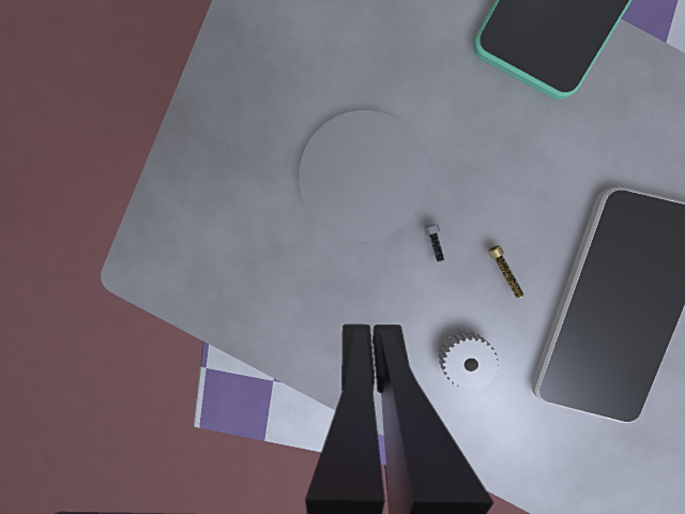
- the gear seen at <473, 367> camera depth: 22 centimetres
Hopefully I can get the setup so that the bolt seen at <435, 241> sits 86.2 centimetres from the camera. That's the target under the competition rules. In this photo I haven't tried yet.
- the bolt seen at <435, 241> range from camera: 21.4 centimetres
